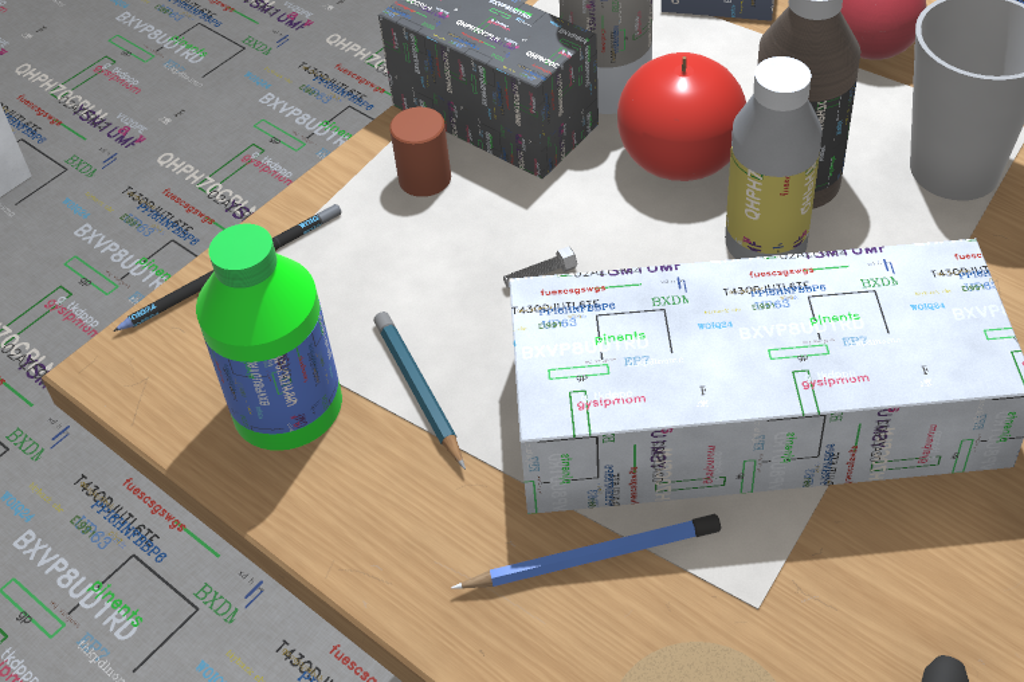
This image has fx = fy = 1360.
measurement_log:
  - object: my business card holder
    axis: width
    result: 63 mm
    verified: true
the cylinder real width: 32 mm.
